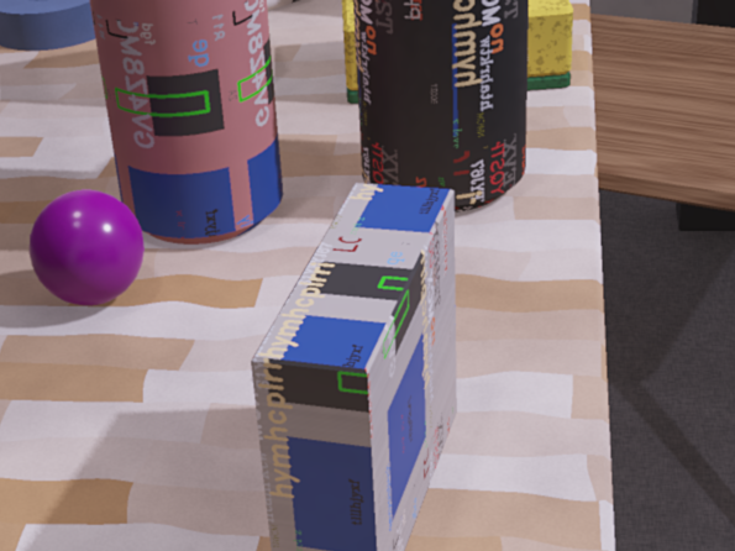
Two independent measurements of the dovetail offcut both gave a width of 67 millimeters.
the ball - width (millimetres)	38
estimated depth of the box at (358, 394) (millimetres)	334
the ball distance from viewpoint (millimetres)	488
